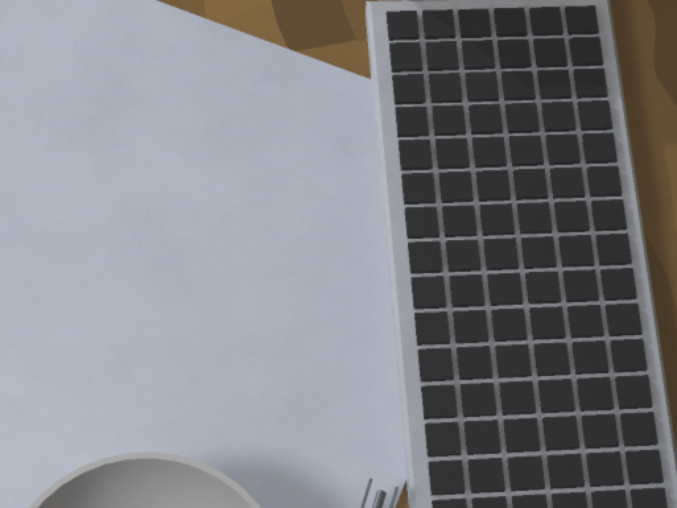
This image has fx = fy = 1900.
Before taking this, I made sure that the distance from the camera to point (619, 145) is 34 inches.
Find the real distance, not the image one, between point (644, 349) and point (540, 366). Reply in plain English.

It comes to 2 inches.

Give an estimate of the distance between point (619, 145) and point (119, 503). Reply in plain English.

I get 11 inches.

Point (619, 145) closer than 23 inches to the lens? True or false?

false

